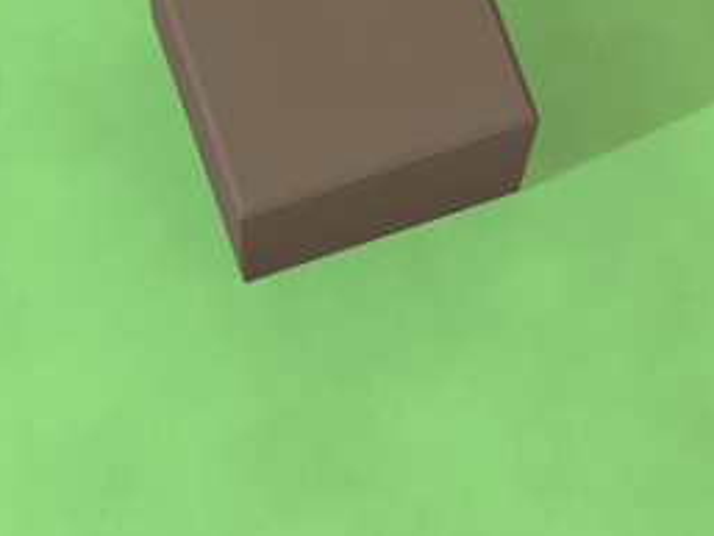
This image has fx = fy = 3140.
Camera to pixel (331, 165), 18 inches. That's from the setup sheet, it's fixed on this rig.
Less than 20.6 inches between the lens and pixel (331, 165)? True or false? True.
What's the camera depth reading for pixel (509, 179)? 19.4 inches from the camera.
